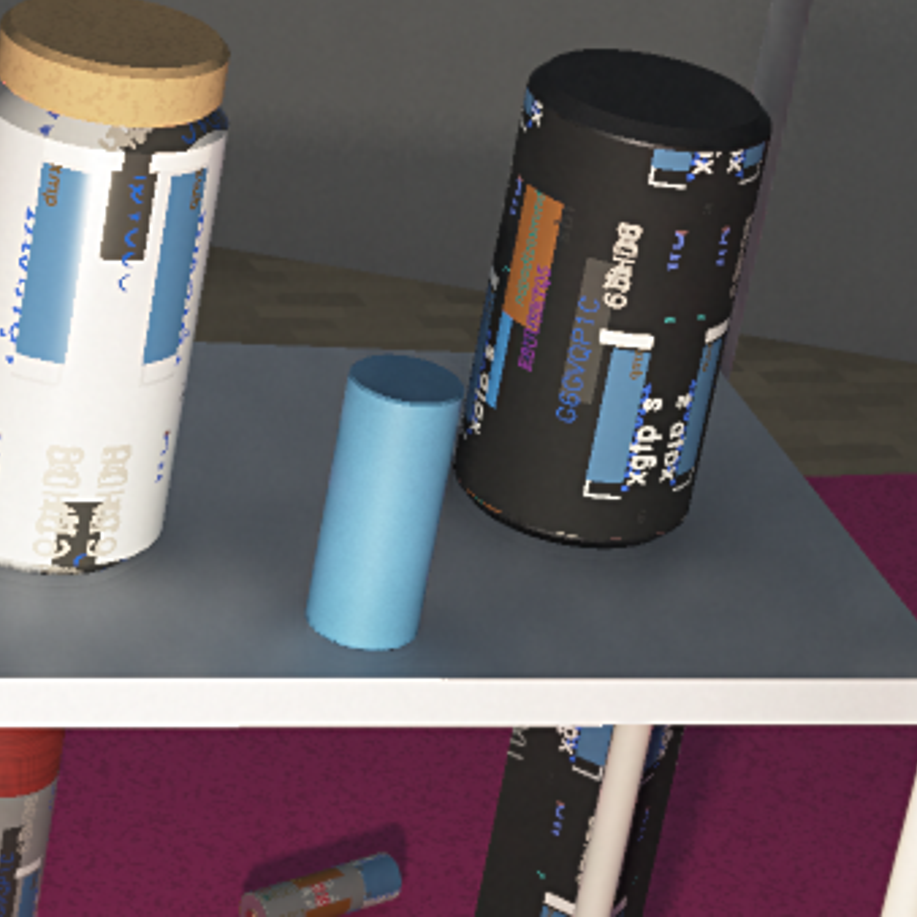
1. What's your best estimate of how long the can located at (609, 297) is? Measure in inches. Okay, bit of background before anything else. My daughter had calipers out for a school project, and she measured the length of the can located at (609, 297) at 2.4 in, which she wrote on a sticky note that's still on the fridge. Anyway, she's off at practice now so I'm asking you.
2.4 in.
